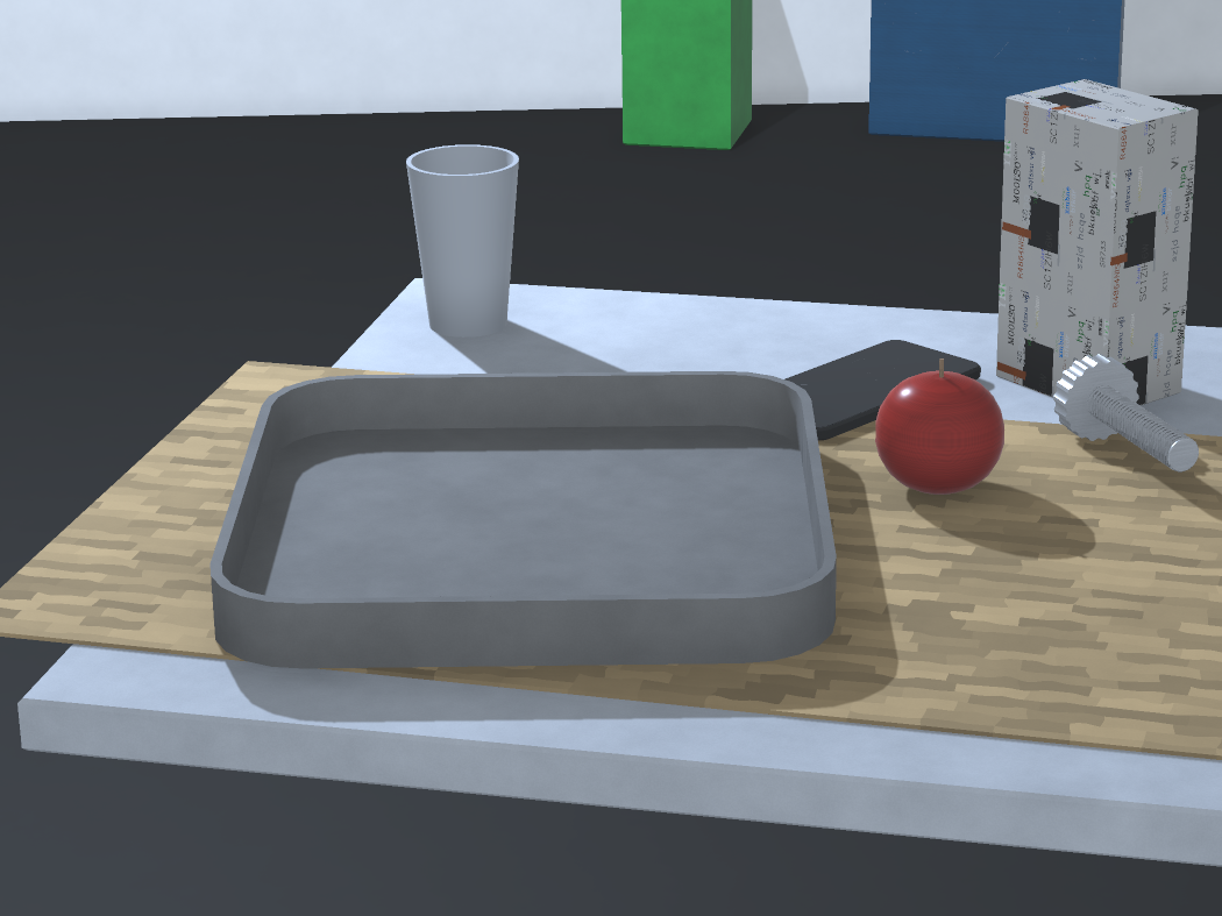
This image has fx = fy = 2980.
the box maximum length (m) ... 0.16
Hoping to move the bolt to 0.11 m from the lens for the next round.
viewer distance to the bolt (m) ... 1.67
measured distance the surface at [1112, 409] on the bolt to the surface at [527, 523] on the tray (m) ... 0.34
